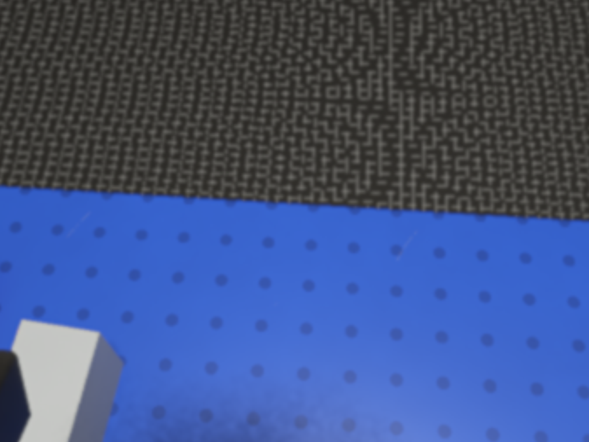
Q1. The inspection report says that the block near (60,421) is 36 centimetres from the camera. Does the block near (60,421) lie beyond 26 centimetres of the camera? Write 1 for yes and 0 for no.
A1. 1

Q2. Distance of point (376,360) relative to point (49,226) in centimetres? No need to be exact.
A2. 21

